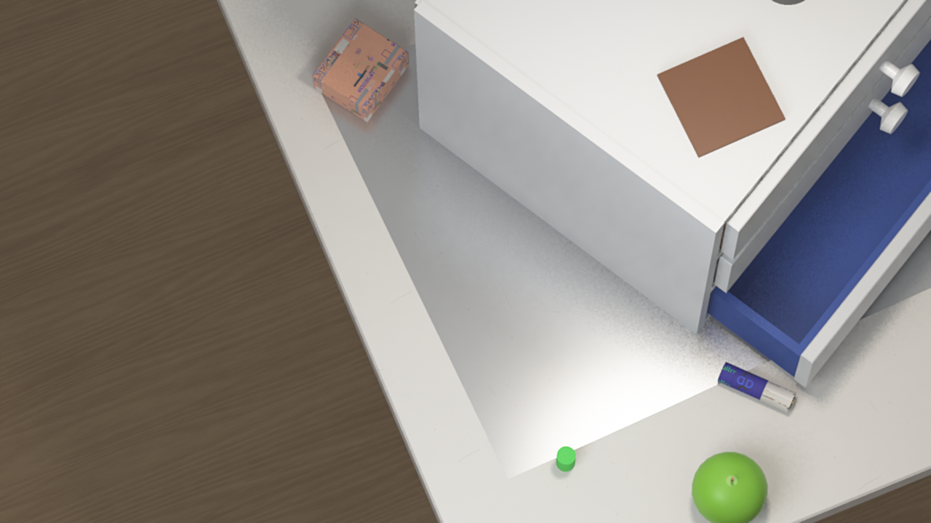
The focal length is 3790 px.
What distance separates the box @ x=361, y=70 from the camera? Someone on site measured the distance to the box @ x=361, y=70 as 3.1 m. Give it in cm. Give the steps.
Depth: about 310.0 cm (from the question)
No estimate is needed, so the answer is 310.0 cm.
